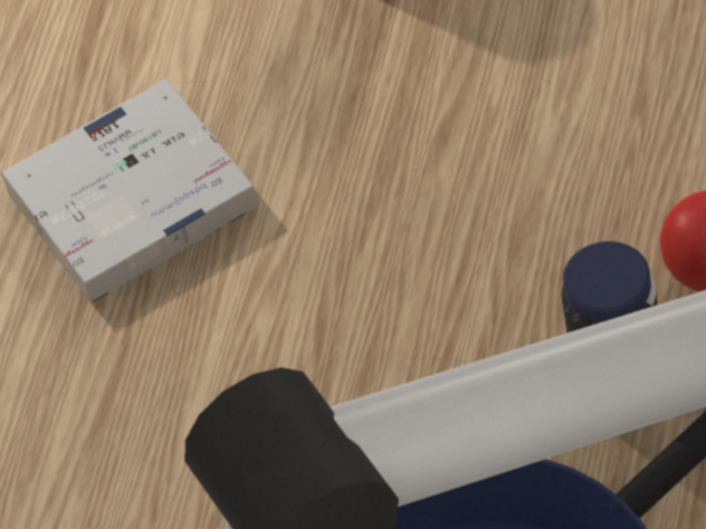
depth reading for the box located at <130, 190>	9.2 ft
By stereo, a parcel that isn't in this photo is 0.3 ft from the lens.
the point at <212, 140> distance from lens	9.3 ft
